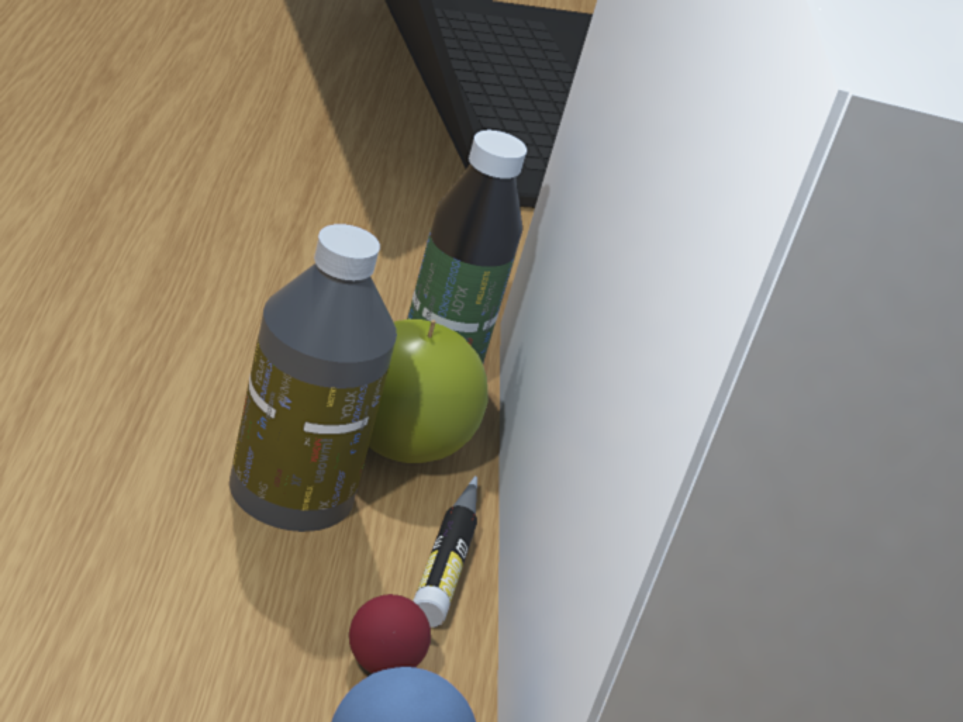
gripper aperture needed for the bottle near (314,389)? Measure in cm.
6.6 centimeters

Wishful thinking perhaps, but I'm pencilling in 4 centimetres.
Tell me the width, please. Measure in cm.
6.6 centimeters

